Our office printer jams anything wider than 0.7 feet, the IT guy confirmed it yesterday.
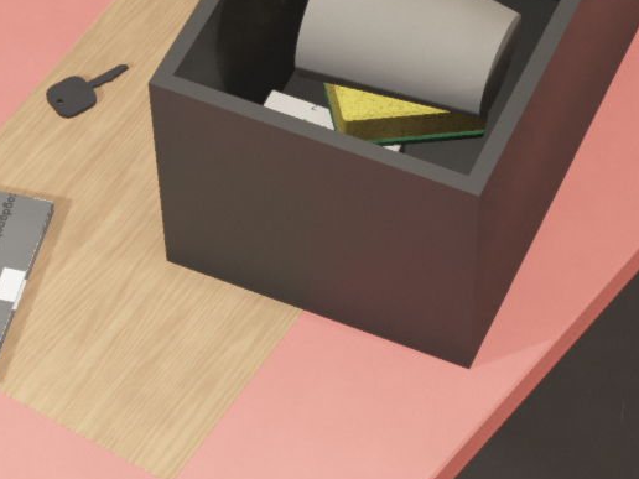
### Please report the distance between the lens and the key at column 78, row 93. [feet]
5.6 feet.

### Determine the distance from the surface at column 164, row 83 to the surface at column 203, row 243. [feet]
0.5 feet.

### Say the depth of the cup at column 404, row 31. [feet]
4.9 feet.

